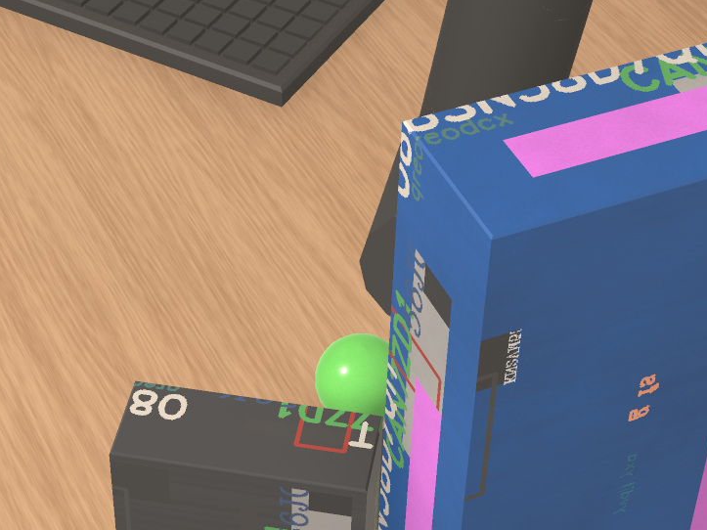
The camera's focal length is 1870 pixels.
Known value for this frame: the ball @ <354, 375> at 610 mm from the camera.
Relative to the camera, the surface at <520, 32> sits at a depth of 444 mm.
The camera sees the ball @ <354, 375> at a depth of 610 mm.
